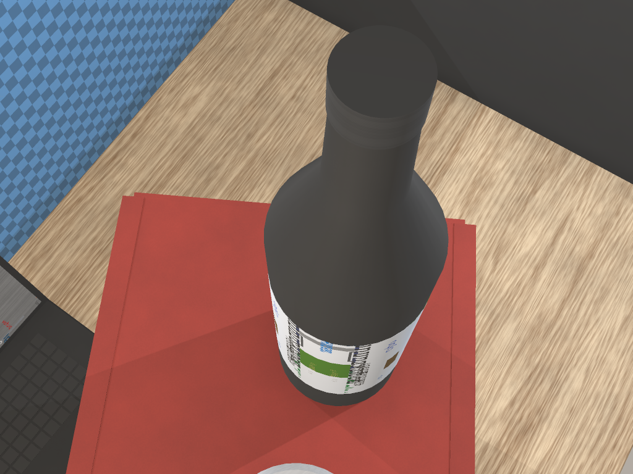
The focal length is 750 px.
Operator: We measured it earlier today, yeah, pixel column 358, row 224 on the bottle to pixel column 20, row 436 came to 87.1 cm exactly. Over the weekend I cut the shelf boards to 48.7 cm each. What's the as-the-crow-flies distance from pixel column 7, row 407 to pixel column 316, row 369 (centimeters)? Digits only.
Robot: 75.7
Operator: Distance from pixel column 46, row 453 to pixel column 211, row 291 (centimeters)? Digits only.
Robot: 61.1
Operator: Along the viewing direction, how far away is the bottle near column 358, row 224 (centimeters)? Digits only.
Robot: 25.9
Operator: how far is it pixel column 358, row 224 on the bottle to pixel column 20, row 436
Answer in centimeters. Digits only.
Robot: 87.1
